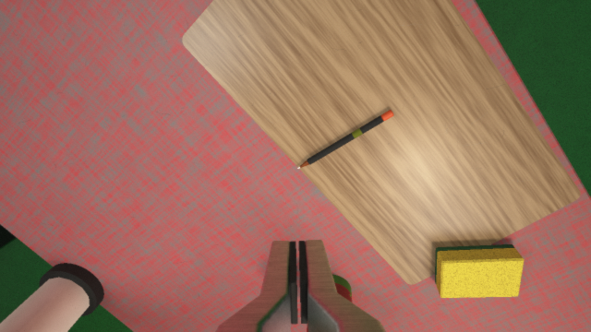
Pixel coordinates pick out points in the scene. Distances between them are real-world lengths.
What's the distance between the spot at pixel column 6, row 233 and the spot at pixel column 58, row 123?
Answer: Approximately 1.608 m.
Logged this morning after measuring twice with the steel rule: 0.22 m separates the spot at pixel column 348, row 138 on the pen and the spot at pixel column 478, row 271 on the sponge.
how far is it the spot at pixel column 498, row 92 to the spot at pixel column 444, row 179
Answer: Approximately 0.104 m.
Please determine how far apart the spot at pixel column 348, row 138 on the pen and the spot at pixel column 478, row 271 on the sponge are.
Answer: 0.22 m.
